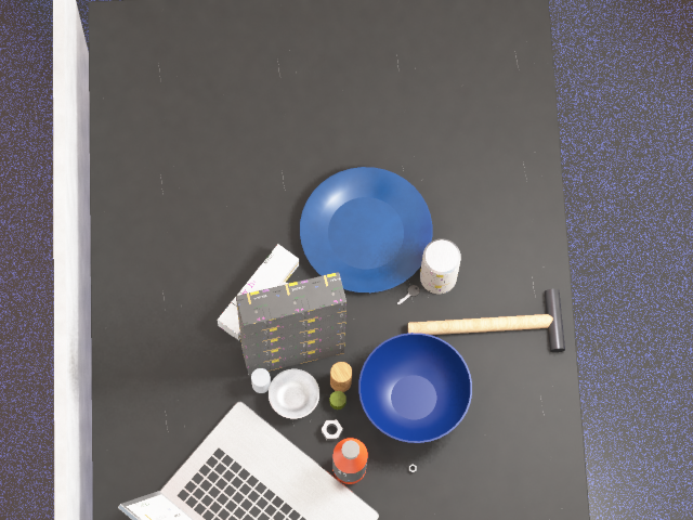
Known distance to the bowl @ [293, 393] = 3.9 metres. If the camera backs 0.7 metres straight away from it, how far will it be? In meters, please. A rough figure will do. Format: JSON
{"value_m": 4.6}
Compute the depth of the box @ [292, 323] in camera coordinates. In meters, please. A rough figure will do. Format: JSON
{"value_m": 3.7}
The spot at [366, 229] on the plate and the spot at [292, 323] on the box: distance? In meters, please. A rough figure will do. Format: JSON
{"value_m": 0.4}
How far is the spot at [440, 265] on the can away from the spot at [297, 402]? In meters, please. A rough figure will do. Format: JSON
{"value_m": 0.4}
